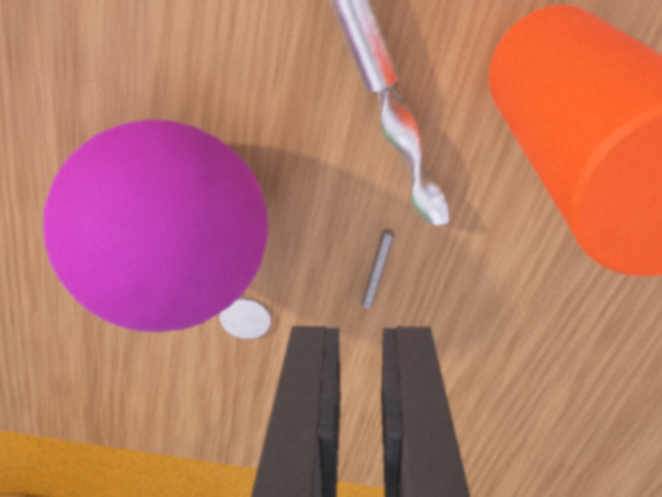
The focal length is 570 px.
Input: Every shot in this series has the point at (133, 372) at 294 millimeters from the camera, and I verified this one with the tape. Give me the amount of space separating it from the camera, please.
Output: 294 millimeters
